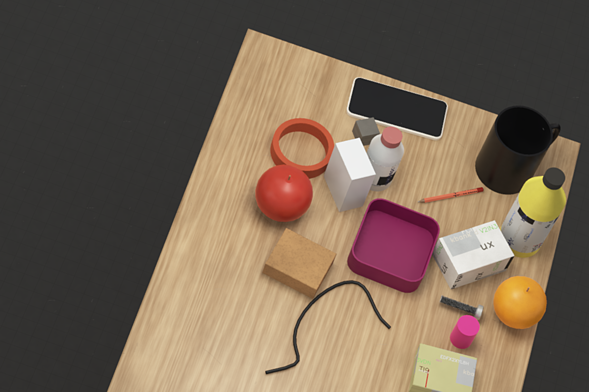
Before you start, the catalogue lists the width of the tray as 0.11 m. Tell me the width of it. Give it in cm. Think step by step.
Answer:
True span ≈ 11.0 cm (from the question)
There's nothing to calculate: the width is 11.0 cm.
